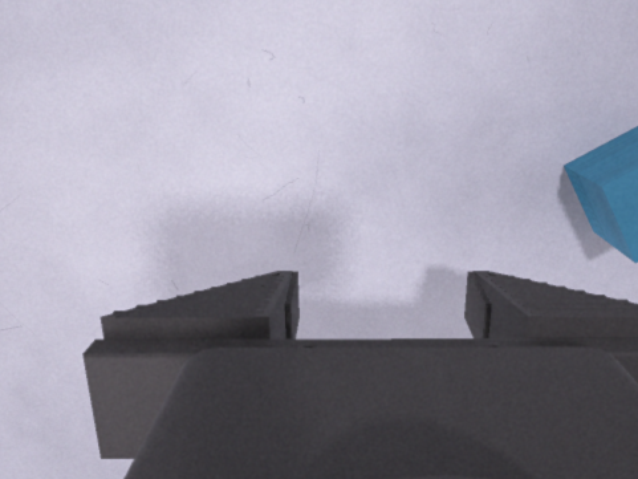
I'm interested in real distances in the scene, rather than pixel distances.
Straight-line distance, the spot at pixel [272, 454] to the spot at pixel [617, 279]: 17 centimetres.
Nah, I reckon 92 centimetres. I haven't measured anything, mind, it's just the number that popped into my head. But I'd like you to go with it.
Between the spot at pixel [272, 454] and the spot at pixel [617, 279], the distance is 17 centimetres.
